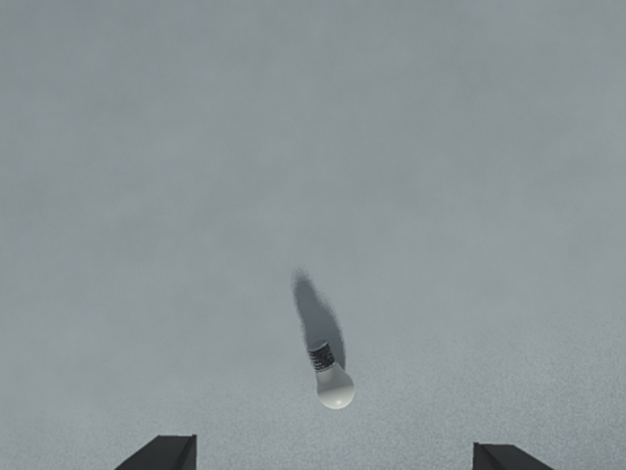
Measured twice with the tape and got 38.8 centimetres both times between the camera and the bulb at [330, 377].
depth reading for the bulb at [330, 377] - 38.8 centimetres
